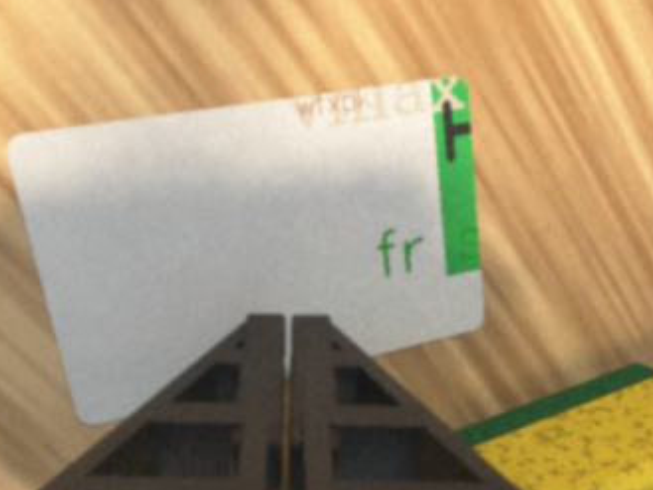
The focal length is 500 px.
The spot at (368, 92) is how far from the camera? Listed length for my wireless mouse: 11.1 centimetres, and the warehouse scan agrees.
Around 9.6 centimetres.
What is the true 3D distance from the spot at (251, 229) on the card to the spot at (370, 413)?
About 4.2 centimetres.
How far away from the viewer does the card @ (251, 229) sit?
It's 9.3 centimetres away.
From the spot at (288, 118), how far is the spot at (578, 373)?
Somewhere around 9.3 centimetres.
